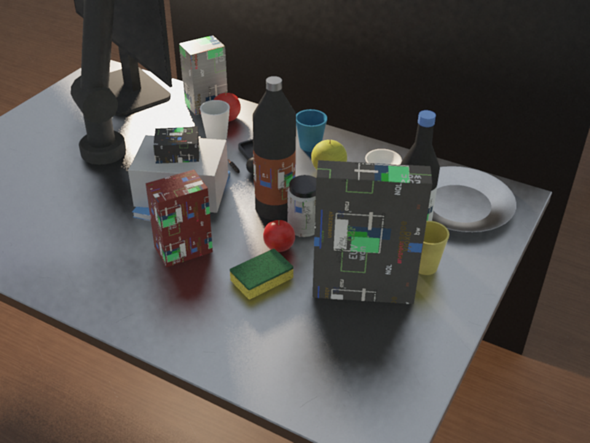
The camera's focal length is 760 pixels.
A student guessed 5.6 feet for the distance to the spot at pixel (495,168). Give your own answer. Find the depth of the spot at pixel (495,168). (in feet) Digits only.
7.1
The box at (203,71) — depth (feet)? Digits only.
6.2
